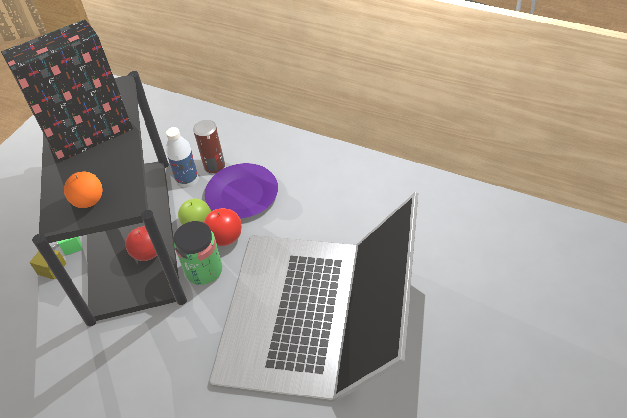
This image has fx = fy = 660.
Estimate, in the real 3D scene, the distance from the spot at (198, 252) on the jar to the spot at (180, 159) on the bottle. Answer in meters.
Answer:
0.29
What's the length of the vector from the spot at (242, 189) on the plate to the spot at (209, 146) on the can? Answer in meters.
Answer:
0.13
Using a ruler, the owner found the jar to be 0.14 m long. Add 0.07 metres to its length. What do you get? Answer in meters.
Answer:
0.21
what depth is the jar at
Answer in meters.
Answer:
1.34
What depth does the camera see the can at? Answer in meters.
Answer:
1.56
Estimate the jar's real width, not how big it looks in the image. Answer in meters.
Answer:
0.08
